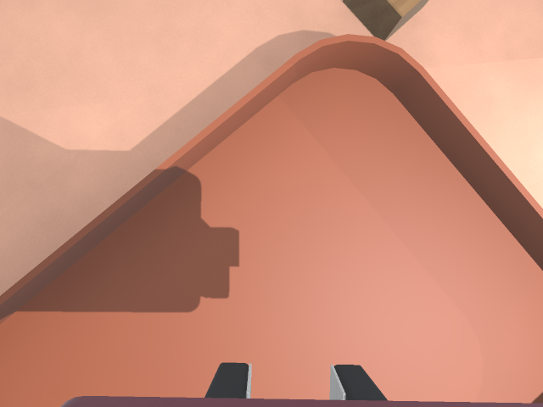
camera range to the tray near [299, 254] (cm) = 22.1
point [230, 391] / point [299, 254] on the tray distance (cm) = 11.8
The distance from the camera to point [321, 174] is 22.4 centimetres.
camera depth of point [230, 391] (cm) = 10.9
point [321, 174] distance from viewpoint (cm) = 22.4
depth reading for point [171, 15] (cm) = 22.6
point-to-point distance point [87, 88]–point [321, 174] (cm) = 13.5
